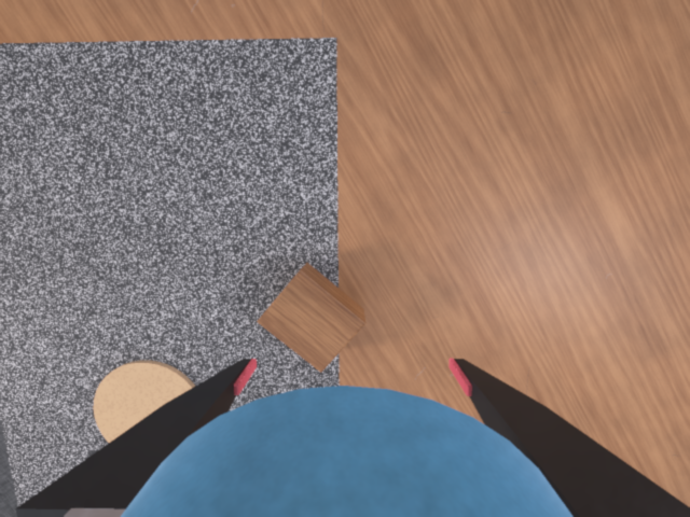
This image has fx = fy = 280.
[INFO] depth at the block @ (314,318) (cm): 18.5
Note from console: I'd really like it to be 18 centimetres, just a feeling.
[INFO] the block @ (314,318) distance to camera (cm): 18.5
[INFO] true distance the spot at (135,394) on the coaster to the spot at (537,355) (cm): 32
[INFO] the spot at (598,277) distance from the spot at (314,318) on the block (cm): 21.1
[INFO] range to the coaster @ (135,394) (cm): 22.7
